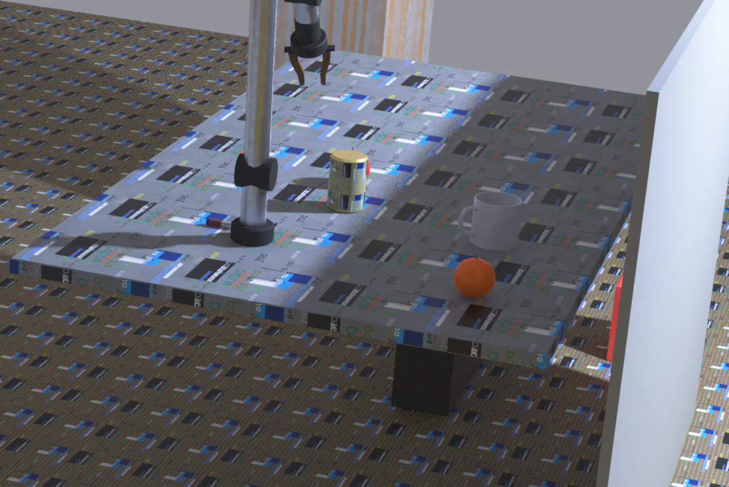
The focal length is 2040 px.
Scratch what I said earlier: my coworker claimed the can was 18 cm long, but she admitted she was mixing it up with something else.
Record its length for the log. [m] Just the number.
0.12

